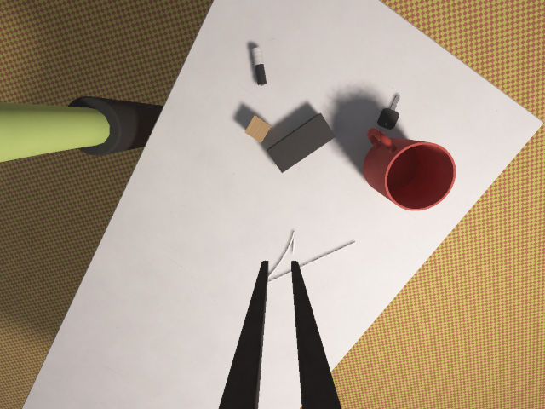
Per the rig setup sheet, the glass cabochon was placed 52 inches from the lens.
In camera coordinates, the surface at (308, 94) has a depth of 17.4 inches.
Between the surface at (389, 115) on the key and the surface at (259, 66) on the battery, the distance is 8.4 inches.
